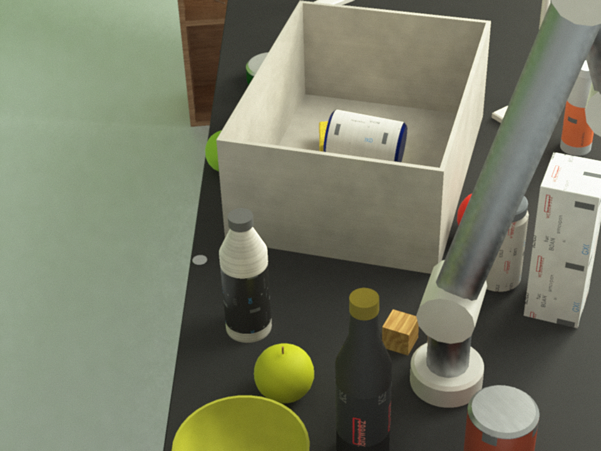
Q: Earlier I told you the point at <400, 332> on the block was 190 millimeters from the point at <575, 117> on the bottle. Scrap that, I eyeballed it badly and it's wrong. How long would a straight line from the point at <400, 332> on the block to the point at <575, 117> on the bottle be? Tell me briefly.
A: Looks like 508 millimeters.
